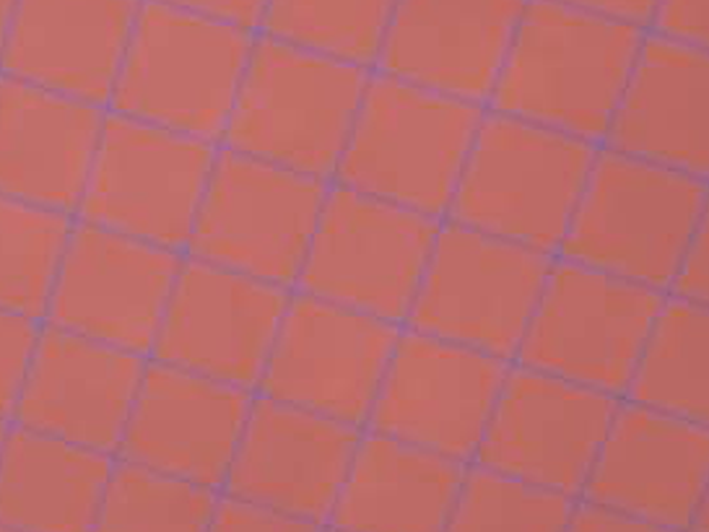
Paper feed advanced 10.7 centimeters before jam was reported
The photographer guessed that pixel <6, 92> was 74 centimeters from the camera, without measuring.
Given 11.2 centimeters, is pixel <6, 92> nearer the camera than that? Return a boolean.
True

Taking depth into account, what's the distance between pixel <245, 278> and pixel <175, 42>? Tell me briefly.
Just about 2.4 centimeters.

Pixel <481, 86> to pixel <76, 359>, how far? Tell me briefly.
Close to 4.8 centimeters.

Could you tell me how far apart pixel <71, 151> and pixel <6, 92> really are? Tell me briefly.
~0.9 centimeters

